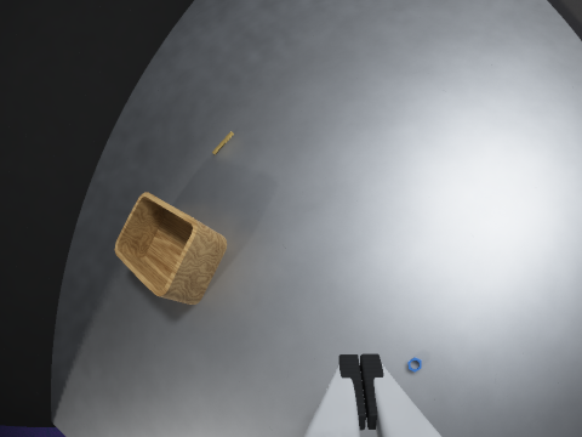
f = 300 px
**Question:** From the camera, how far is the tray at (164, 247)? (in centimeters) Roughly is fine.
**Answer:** 33 centimeters

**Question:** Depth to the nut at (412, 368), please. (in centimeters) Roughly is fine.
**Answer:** 19 centimeters

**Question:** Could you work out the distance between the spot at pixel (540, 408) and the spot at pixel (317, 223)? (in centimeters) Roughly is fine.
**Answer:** 24 centimeters

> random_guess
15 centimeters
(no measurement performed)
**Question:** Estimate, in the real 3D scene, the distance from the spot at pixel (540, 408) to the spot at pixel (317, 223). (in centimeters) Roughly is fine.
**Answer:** 24 centimeters

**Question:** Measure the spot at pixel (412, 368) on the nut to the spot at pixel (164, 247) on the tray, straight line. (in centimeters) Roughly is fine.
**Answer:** 29 centimeters

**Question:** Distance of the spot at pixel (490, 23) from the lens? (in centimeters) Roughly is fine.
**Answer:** 28 centimeters

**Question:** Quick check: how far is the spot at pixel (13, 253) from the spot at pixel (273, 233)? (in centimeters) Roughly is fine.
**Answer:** 45 centimeters

